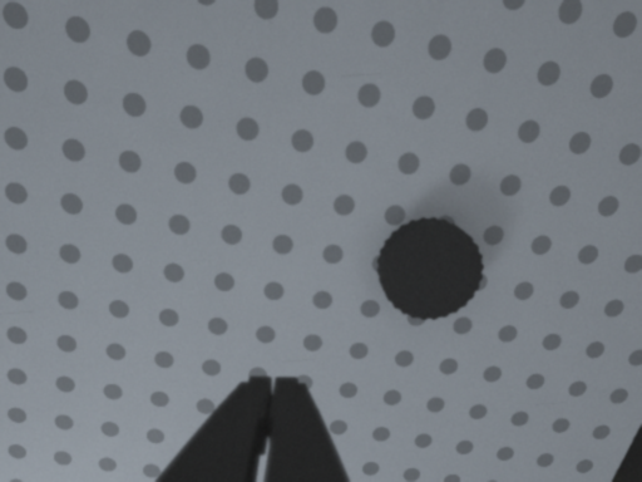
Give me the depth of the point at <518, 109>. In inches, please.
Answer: approximately 7.4 inches
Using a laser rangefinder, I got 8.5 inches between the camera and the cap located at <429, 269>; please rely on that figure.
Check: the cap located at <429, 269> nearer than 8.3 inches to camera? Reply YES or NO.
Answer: NO
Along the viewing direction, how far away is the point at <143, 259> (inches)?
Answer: approximately 8.9 inches
